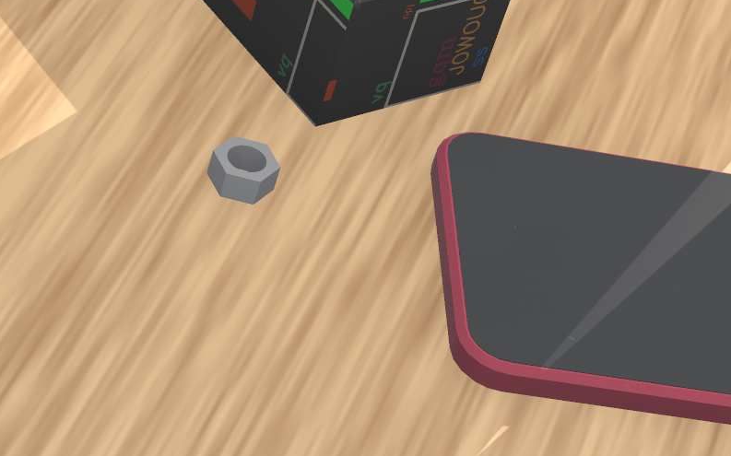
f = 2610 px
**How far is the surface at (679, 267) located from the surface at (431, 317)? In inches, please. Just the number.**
2.3

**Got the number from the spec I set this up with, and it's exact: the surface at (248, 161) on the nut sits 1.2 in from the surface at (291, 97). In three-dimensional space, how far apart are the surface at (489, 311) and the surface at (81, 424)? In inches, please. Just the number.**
3.9

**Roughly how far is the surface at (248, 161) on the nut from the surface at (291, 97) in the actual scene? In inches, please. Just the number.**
1.2

